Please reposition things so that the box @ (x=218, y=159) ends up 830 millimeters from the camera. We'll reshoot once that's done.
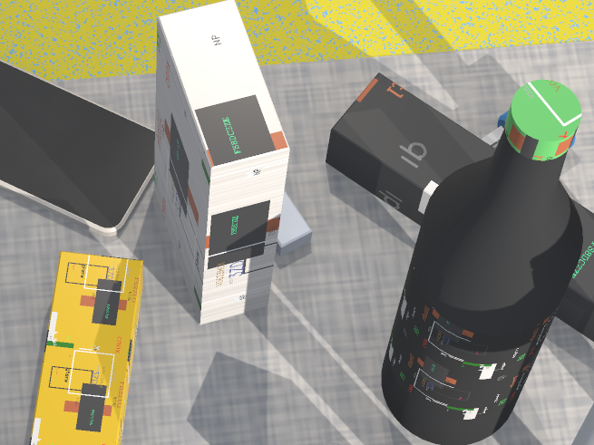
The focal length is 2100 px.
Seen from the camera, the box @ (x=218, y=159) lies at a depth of 993 millimeters.
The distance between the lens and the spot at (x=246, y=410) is 1134 millimeters.
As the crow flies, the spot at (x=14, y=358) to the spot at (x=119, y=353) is 69 millimeters.
